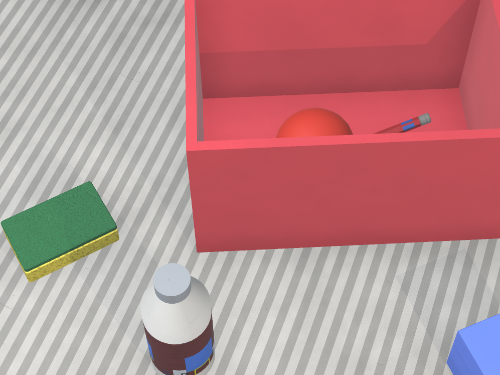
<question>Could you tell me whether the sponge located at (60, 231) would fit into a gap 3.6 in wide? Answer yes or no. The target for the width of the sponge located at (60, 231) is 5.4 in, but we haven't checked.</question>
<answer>Yes</answer>
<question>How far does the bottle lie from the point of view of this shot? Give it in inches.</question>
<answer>32 in</answer>
